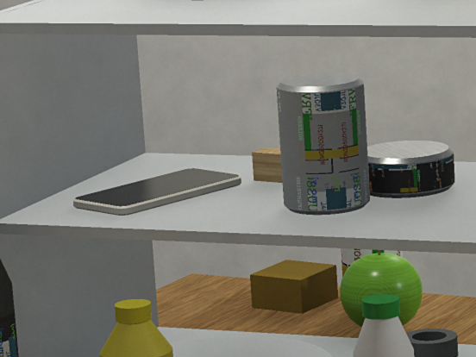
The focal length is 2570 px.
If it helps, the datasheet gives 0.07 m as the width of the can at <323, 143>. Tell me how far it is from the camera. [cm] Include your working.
True size = 7.0 cm (from the question)
Edge pixels: (280, 146), (366, 141)
Size in pixels = sqrt((366 - 280)**2 + (146 - 141)**2) = 86 px
Distance from the camera = focal length * true size / size in pixels = 2570 * 7.0 / 86 = 209.2 cm
